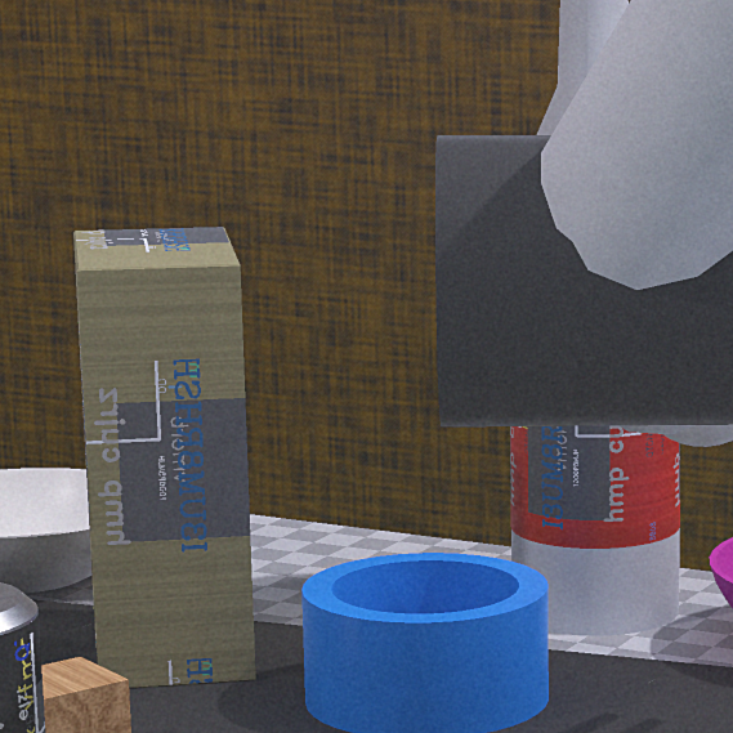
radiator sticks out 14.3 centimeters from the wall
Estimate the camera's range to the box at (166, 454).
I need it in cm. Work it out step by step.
Physical size ≈ 19.2 cm
Edge pixels: (155, 229), (179, 684)
Size in pixels = √((179 - 155)² + (684 - 229)²) = 456 px
Focal length ≈ 2760 px
Distance = focal length · physical size / size in pixels = 2760 · 19.2 / 456 = 116.2 cm
